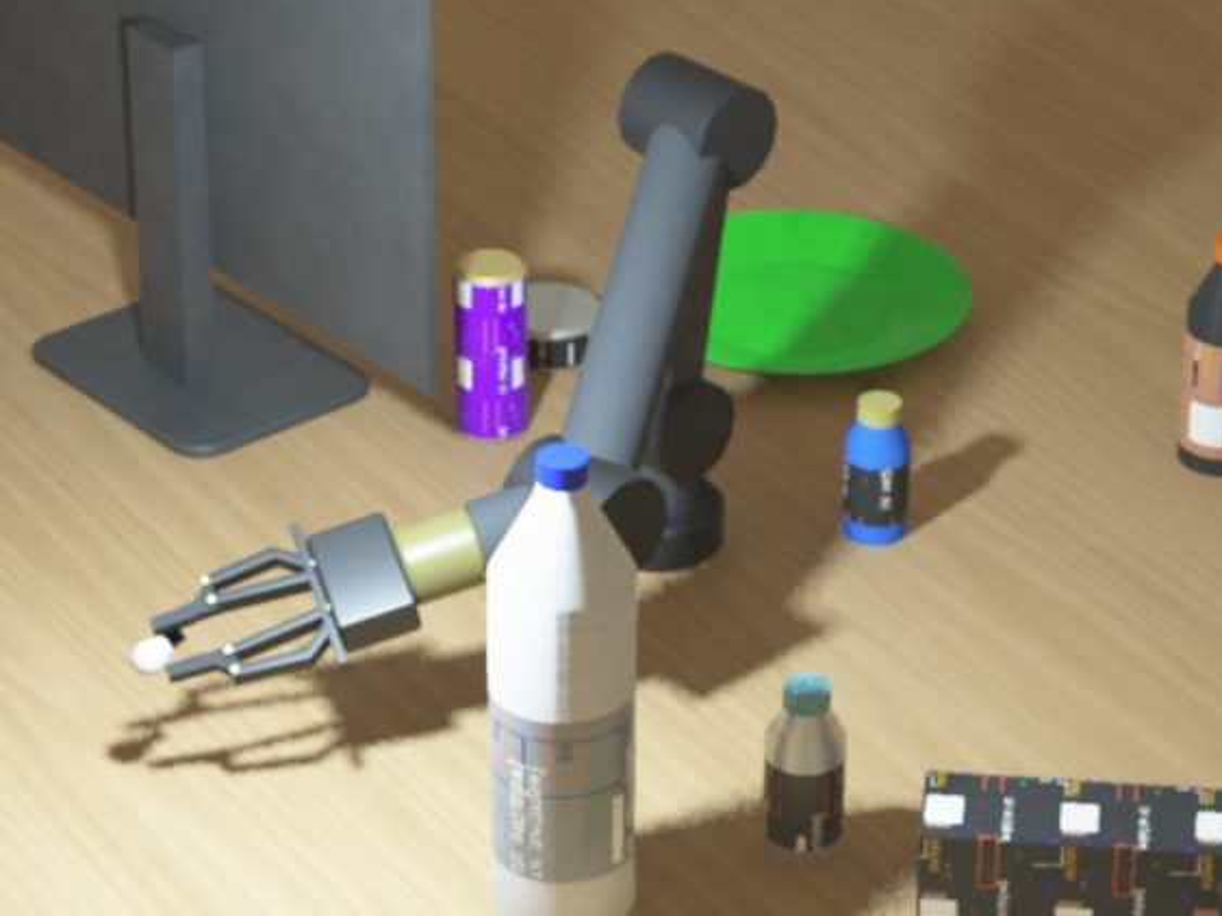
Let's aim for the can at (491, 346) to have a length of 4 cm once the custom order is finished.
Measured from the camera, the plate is 351 cm away.
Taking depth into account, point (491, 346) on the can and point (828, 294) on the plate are 35 cm apart.
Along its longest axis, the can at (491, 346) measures 14 cm.
